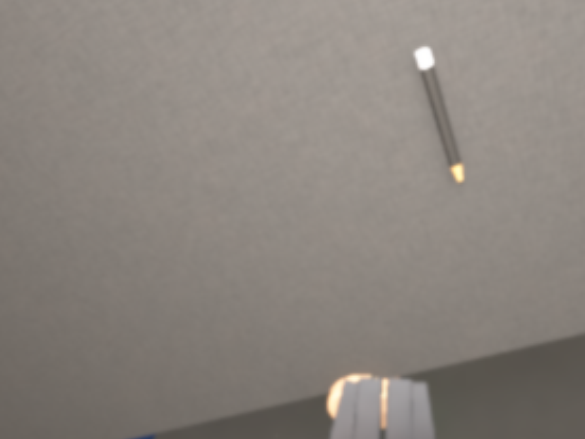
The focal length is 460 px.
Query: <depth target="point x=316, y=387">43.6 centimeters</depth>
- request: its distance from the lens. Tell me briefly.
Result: Based on your figure, 43.6 centimeters.
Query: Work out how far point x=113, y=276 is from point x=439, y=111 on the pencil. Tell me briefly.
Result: I get 29.1 centimeters.
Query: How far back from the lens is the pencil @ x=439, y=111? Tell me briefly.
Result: Depth: 26.8 centimeters.
